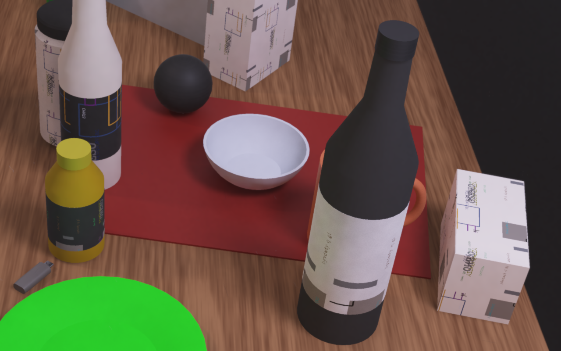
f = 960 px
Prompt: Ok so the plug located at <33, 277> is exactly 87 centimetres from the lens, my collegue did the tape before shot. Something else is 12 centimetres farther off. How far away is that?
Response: 99 centimetres

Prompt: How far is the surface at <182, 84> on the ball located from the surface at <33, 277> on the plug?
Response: 29.3 centimetres

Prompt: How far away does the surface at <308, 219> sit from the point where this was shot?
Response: 98.4 centimetres

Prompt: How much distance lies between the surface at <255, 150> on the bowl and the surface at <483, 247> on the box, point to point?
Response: 29.6 centimetres

